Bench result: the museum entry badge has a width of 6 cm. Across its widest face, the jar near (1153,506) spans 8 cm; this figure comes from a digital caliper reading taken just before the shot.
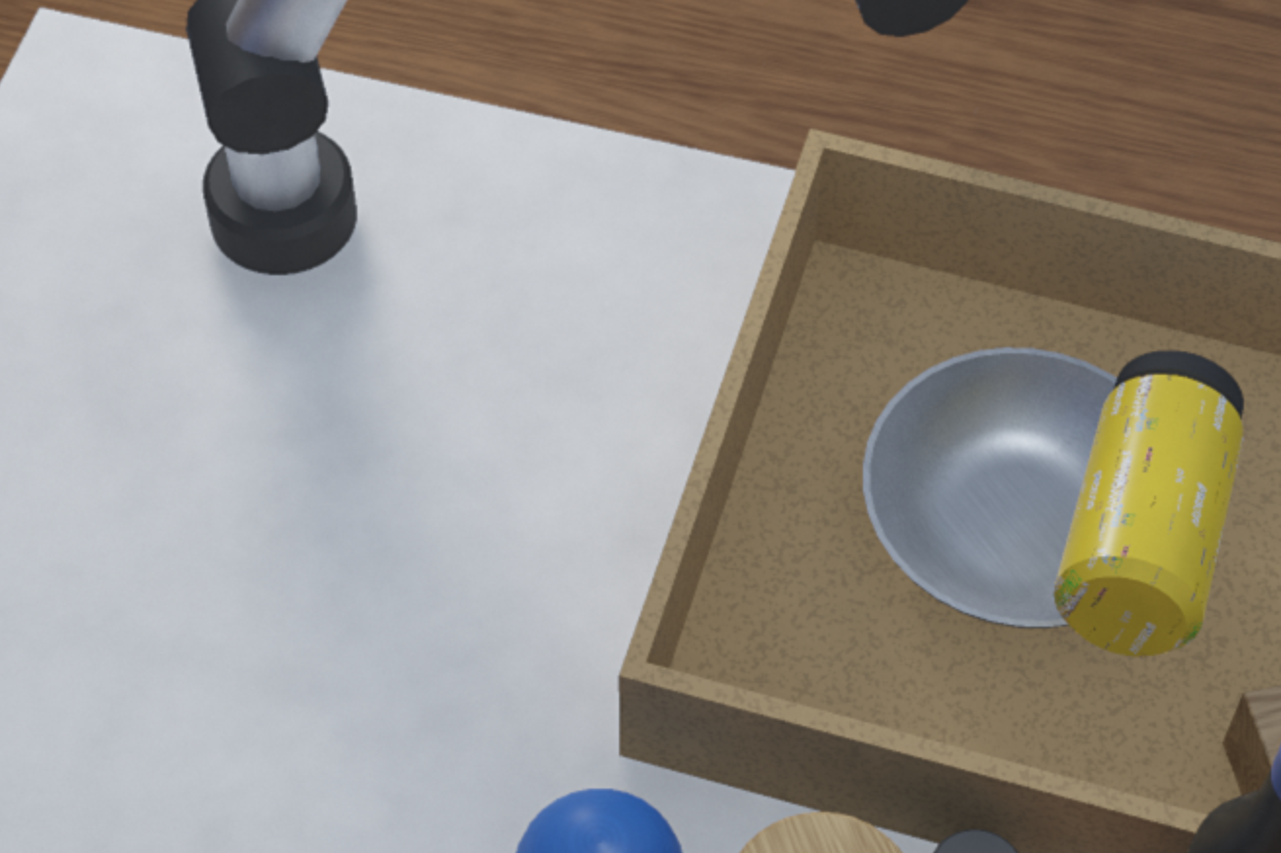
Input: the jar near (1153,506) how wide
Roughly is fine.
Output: 8 cm.
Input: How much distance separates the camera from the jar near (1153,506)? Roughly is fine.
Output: 147 cm.
